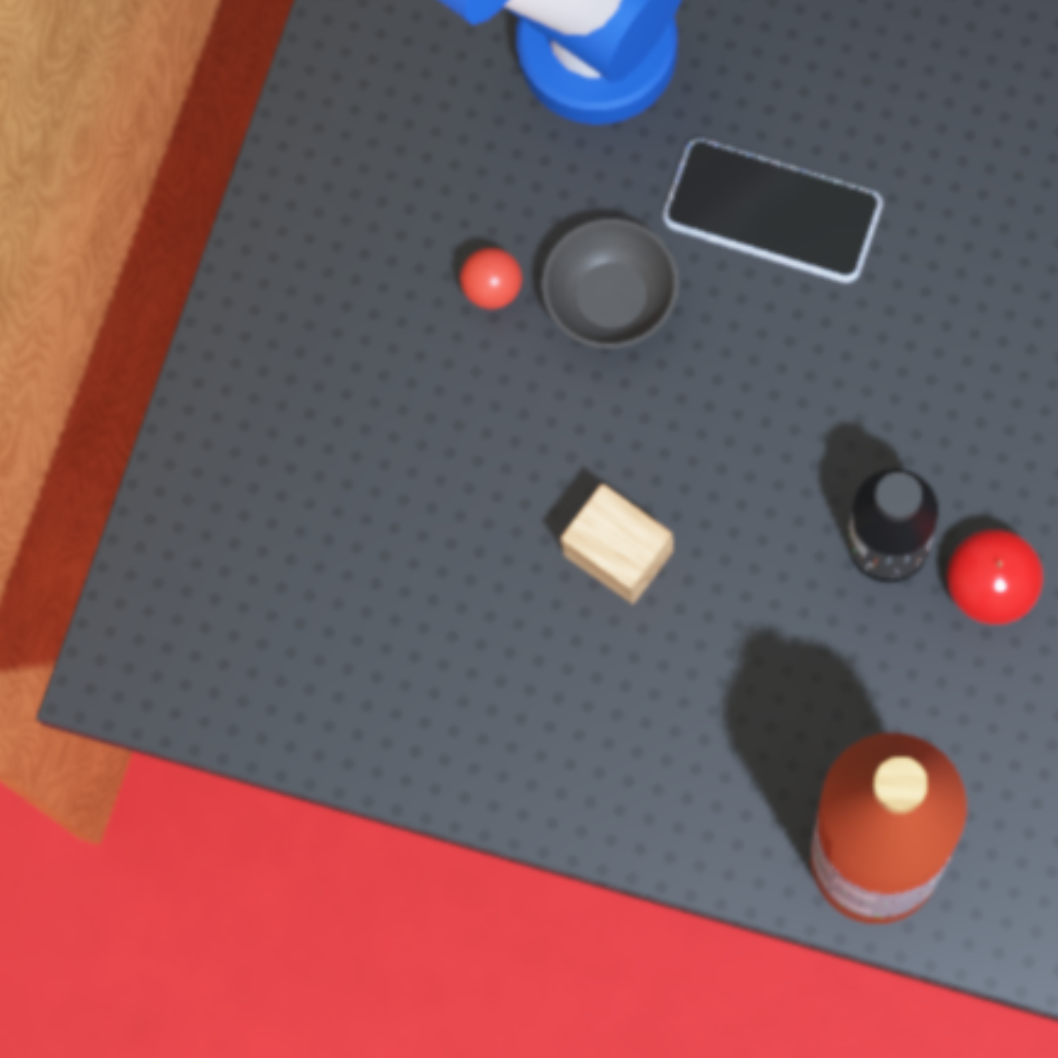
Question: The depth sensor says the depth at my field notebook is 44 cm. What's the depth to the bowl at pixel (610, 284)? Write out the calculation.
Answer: Physical size ≈ 9.4 cm
Endpoints: (544, 284), (676, 284)
Size in pixels = 676 − 544 = 132 px
Focal length ≈ 3040 px
Depth = focal length × physical size / size in pixels = 3040 × 9.4 / 132 = 216.5 cm
